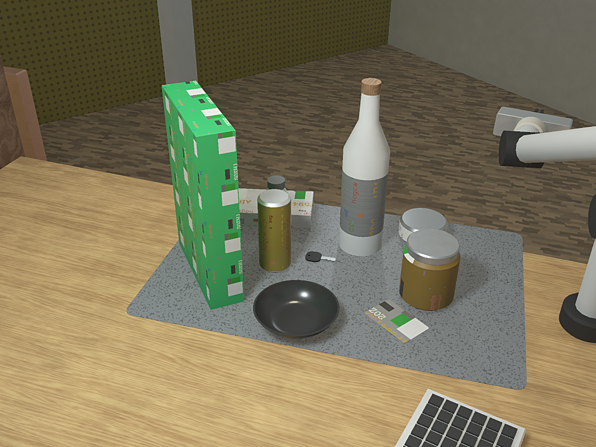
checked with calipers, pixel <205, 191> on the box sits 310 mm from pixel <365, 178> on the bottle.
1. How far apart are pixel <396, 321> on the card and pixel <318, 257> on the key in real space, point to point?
Roughly 219 mm
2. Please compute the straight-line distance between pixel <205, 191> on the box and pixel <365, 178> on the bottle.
310 mm
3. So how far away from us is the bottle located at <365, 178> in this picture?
Roughly 1166 mm
